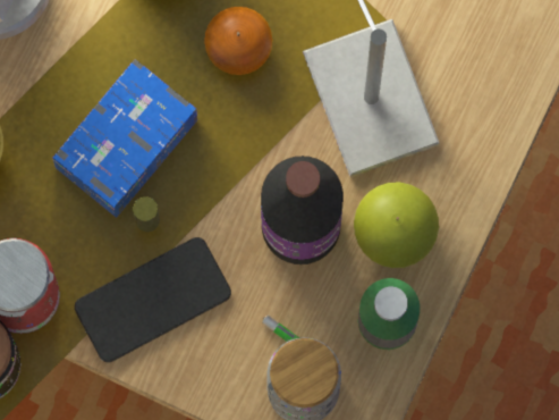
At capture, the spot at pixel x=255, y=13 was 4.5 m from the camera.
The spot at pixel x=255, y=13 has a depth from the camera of 4.5 m.
